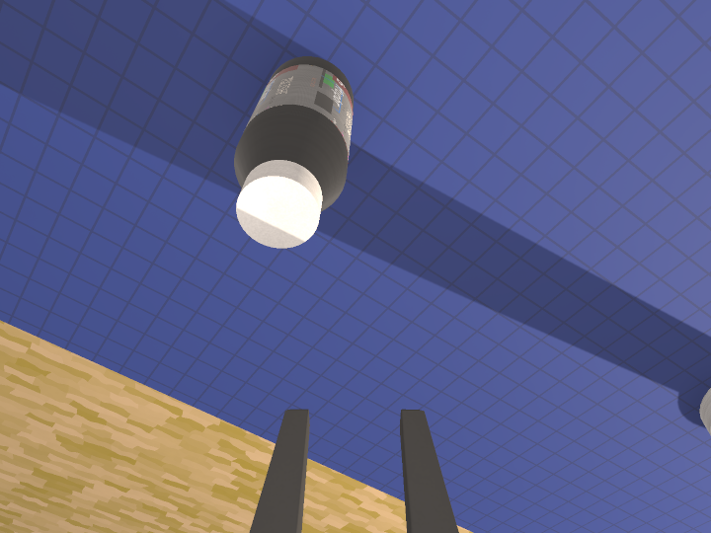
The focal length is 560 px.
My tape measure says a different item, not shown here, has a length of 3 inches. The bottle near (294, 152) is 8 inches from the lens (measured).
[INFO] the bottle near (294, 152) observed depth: 8 inches.
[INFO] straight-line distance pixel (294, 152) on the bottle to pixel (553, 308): 9 inches.
